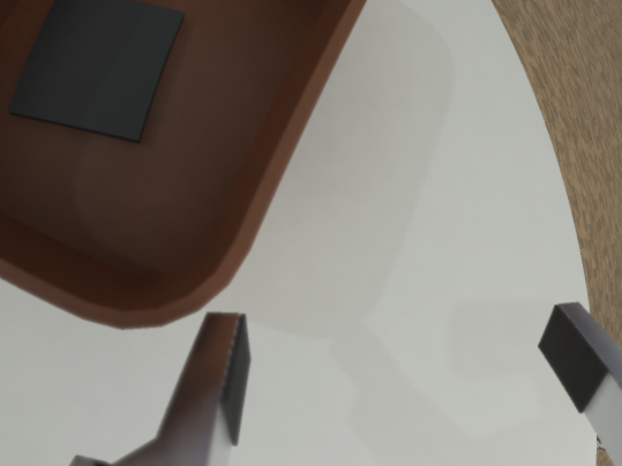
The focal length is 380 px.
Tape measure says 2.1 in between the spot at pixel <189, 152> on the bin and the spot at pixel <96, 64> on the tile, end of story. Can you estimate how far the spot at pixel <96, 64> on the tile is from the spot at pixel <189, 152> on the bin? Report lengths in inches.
2.1
